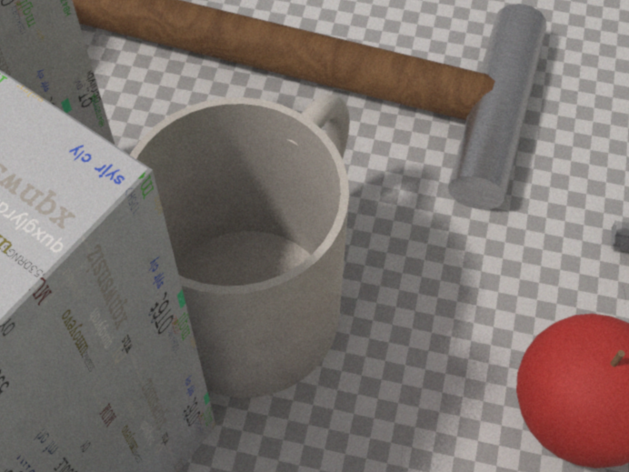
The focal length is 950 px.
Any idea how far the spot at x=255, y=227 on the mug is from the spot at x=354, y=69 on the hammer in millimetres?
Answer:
95 mm
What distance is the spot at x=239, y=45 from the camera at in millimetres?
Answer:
478 mm
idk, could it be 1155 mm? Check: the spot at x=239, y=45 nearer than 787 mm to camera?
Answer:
yep
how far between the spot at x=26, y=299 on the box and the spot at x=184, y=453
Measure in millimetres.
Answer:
186 mm
